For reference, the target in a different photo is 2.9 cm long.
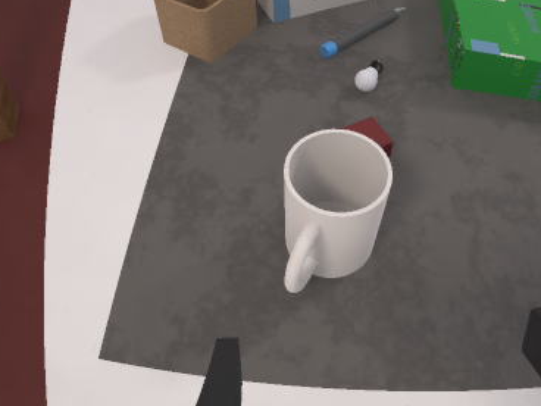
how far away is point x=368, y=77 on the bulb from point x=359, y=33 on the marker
8.4 cm.
